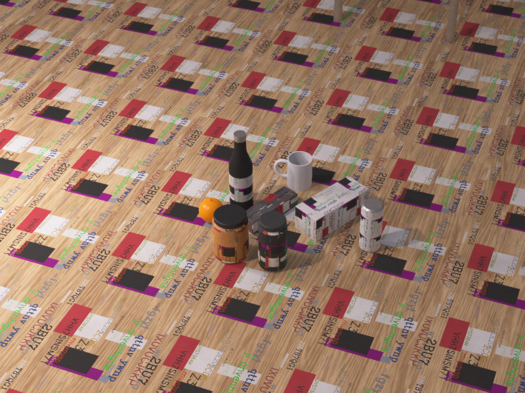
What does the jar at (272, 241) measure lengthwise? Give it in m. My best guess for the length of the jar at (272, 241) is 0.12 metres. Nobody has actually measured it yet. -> 0.15
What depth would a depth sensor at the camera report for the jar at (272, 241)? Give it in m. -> 2.34
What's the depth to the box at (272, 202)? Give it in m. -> 2.55
